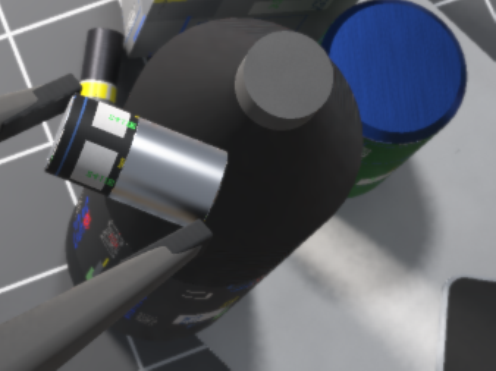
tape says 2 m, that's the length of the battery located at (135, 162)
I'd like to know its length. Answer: It looks closer to 2 inches, so I'd double-check that 2 m.
